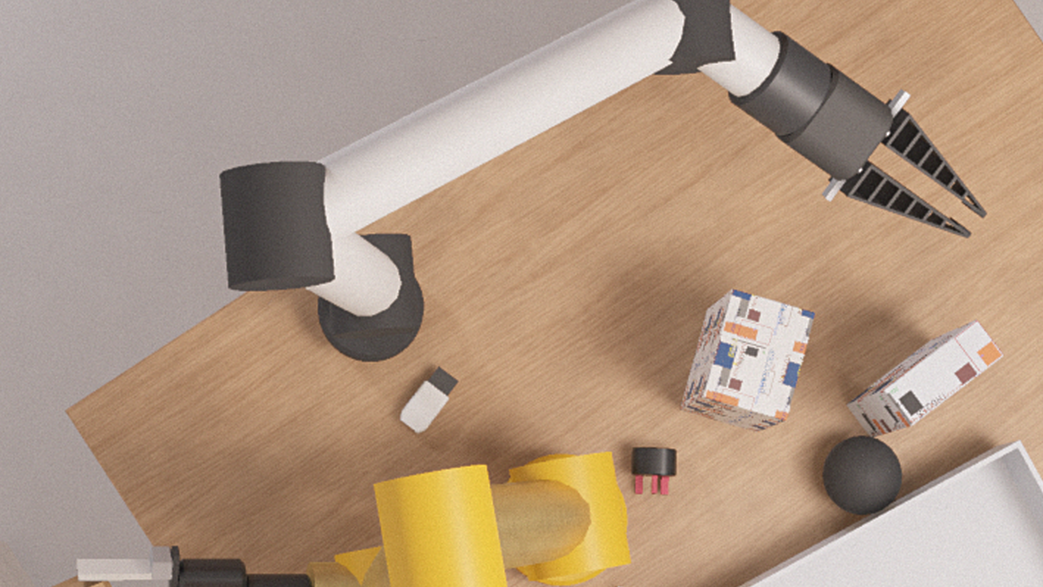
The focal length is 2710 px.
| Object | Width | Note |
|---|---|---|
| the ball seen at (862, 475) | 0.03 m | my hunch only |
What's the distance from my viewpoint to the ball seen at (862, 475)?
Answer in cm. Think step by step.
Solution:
True span ≈ 6.5 cm
Opposite edges: (823, 475), (901, 475)
Span in the image = 901 - 823 = 78 px
Depth = focal length × true span / span in the image = 2710 × 6.5 / 78 = 225.8 cm
